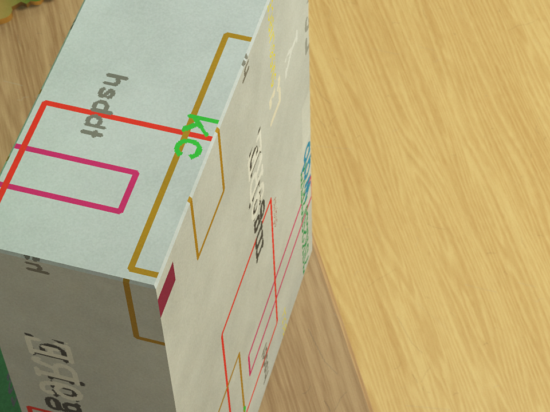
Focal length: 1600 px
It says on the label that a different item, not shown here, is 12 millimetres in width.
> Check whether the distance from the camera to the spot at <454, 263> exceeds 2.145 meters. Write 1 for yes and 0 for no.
0
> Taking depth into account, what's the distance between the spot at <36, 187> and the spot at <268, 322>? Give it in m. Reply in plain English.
Straight-line distance, the spot at <36, 187> to the spot at <268, 322>: 0.191 meters.
